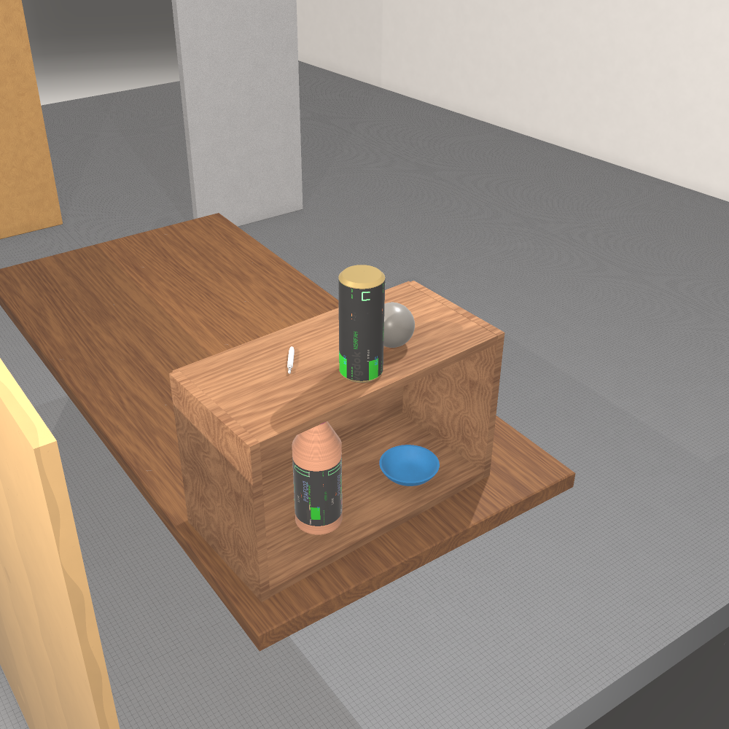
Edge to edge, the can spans 51 mm.
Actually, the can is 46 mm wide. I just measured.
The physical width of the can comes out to 46 mm.
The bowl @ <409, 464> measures 75 mm across.
